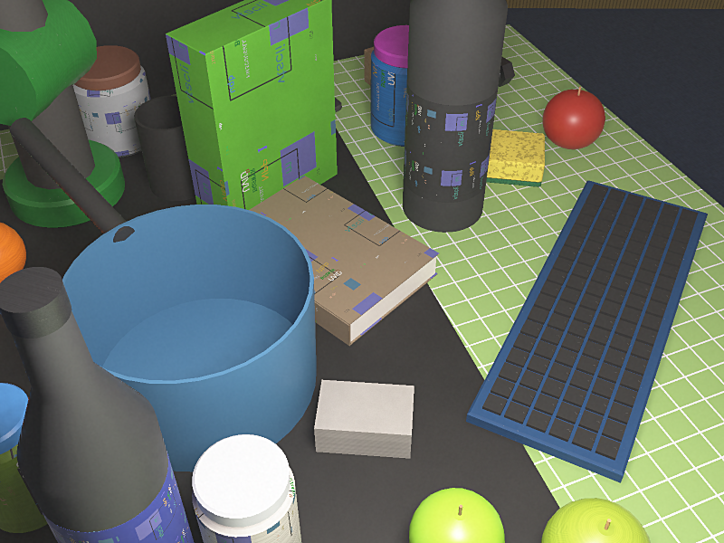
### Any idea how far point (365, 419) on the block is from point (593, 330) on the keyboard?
Approximately 233 mm.

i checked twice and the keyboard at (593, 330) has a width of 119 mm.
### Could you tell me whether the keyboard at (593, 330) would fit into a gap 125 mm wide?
Yes.

